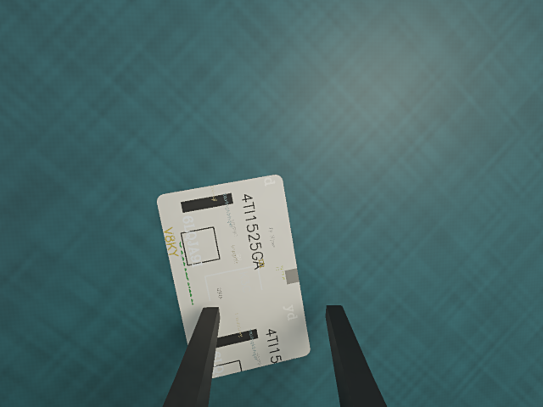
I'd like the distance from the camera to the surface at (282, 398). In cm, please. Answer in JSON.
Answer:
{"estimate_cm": 15.7}
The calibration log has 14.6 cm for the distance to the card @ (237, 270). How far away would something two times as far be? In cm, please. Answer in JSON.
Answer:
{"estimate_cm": 29.2}
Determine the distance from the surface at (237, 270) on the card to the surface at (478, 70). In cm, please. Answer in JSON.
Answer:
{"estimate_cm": 14.3}
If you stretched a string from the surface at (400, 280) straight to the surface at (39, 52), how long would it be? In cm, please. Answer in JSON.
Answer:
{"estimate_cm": 18.1}
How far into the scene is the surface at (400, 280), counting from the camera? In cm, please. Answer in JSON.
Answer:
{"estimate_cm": 15.8}
